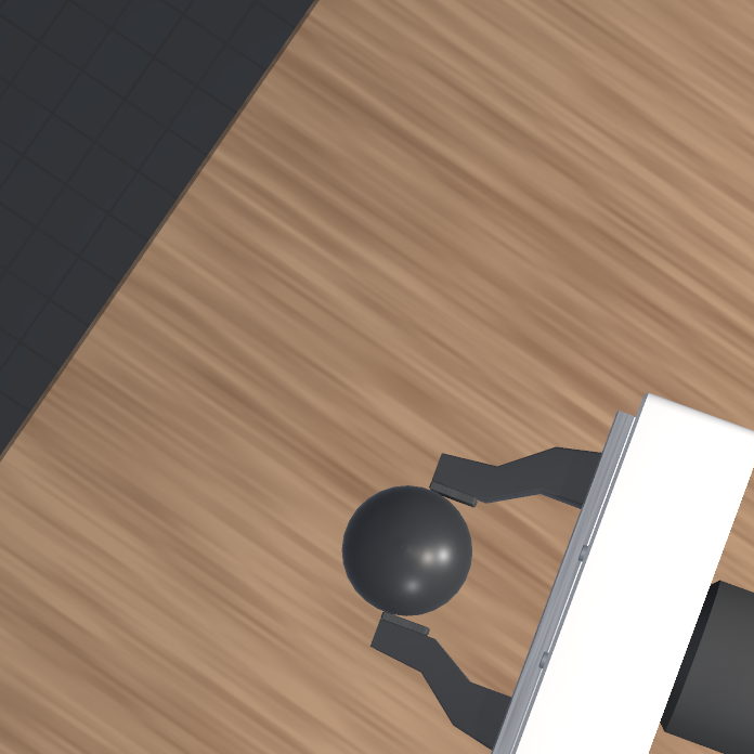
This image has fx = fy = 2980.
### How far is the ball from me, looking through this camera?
35 inches.

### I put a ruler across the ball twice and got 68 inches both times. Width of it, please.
It looks closer to 1.5 inches, so I'd double-check that 68 inches.

